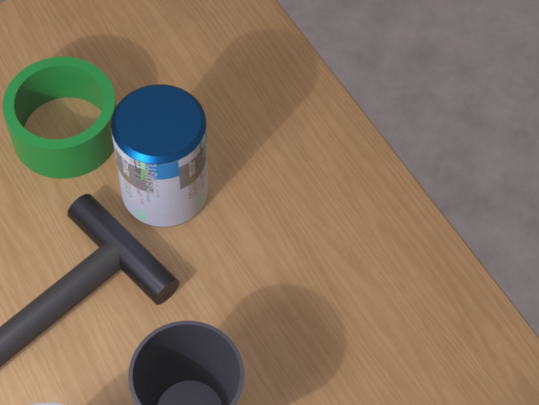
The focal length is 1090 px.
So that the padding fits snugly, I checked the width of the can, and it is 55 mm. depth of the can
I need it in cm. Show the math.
Real size = 5.5 cm, as given
Edges: (116, 162), (206, 148)
Size in pixels = √((206 − 116)² + (162 − 148)²) = 91 px
Depth = focal length × real size / size in pixels = 1090 × 5.5 / 91 = 65.9 cm
